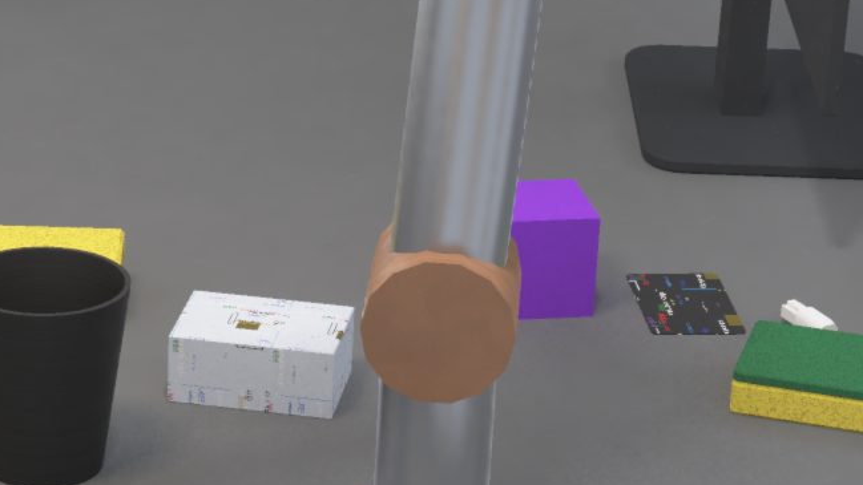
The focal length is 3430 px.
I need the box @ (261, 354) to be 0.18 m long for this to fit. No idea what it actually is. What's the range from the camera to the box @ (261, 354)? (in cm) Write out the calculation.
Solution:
True span ≈ 10.0 cm
Edge pixels: (169, 345), (352, 364)
Span in the image = √((352 − 169)² + (364 − 345)²) = 184 px
Depth = focal length × true span / span in the image = 3430 × 10.0 / 184 = 186.4 cm
